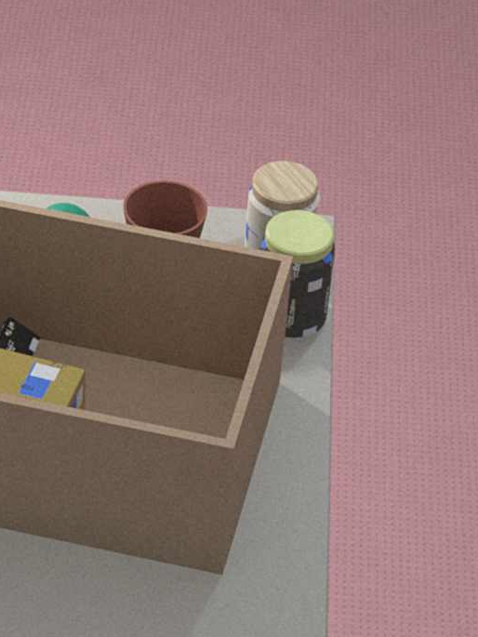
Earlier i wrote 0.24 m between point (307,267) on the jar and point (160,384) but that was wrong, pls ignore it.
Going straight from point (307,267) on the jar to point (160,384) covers 0.19 m.
